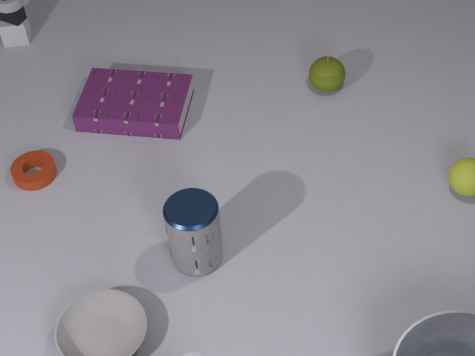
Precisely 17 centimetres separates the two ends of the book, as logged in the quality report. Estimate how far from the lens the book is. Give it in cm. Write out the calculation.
Physical size ≈ 17.0 cm (from the question)
Opposite edges: (79, 98), (188, 107)
Size in the image = sqrt((188 - 79)^2 + (107 - 98)^2) = 109 px
Focal length ≈ 800 px
Depth = focal length * physical size / size in the image = 800 * 17.0 / 109 = 124.8 cm
